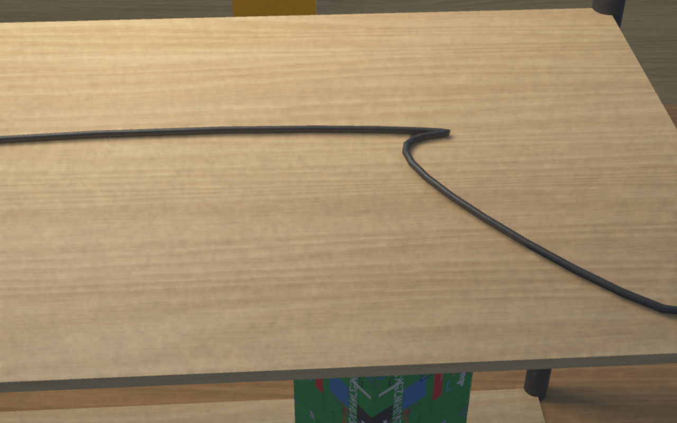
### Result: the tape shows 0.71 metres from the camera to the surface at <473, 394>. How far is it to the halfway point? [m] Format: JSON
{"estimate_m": 0.355}

